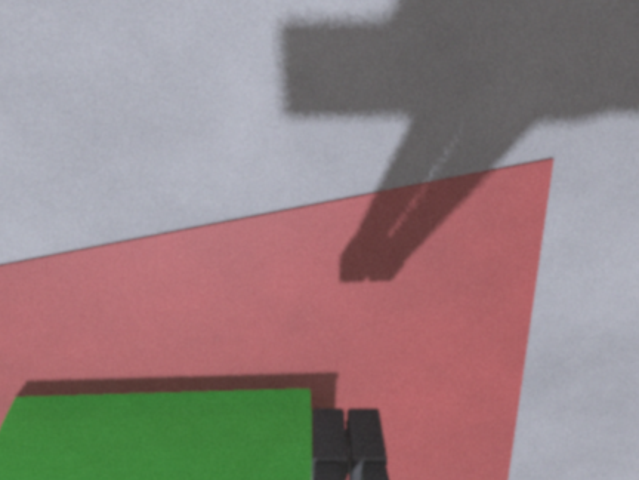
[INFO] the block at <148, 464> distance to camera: 15.7 centimetres
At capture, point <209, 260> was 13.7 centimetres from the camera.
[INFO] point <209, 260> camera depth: 13.7 centimetres
